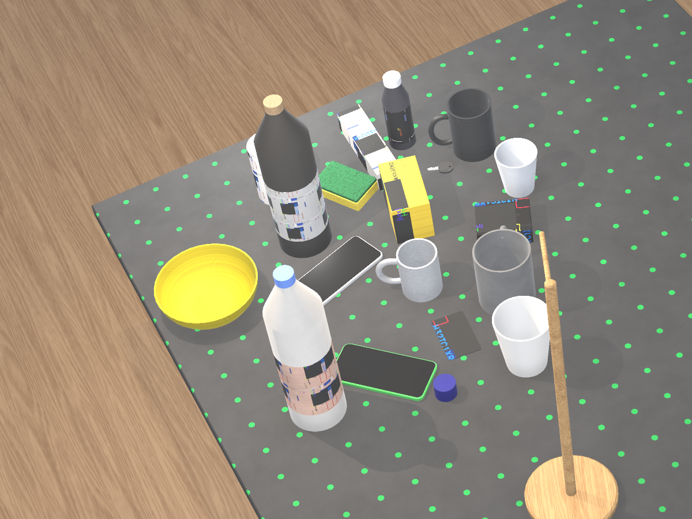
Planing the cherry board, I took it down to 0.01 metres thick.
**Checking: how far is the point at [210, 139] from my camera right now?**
4.43 metres

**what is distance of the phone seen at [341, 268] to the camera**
2.99 metres

